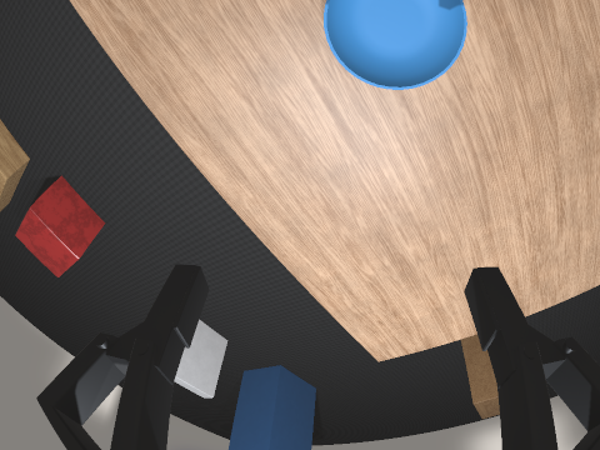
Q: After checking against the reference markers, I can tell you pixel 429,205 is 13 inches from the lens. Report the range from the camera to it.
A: Depth: 13 inches.
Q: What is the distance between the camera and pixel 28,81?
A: 32.6 inches from the camera.
